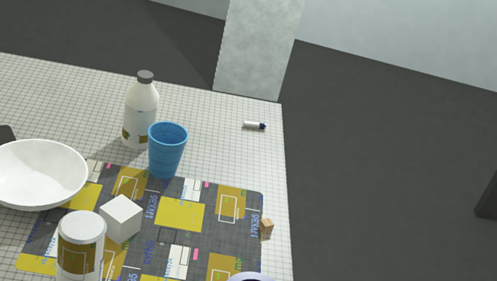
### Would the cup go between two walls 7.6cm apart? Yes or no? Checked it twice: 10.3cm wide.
No

